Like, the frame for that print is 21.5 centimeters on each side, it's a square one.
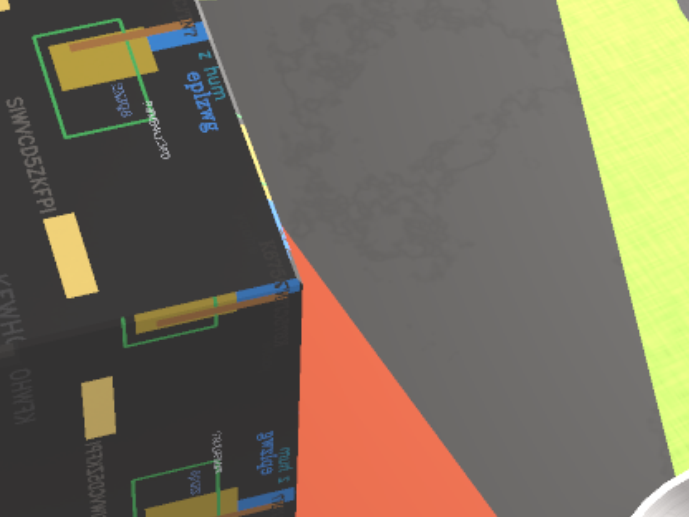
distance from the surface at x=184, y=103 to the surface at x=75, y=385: 5.1 centimeters
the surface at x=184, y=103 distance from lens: 44.9 centimeters
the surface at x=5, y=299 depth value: 42.4 centimeters
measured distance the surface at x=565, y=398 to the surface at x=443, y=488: 37.9 centimeters
